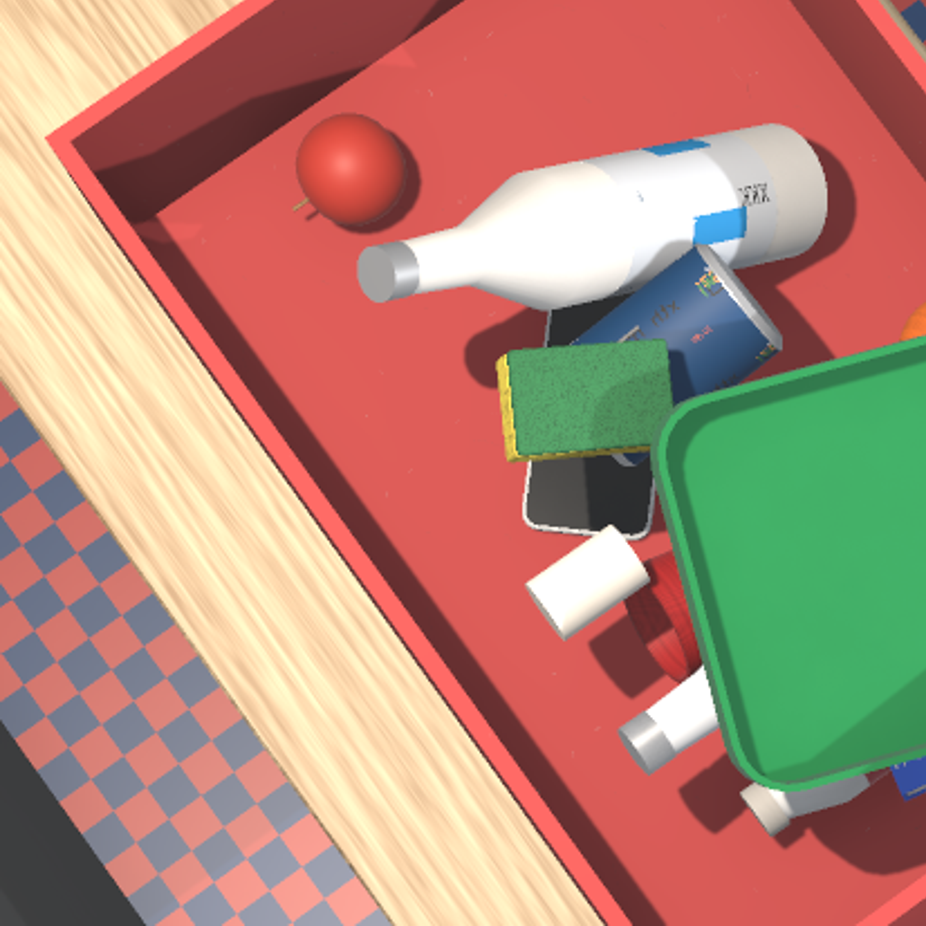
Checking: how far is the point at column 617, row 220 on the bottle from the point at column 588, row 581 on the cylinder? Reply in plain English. Estimated: 0.6 feet.
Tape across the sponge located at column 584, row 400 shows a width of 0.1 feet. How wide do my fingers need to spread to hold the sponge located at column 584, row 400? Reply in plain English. It's 0.1 feet, as stated.
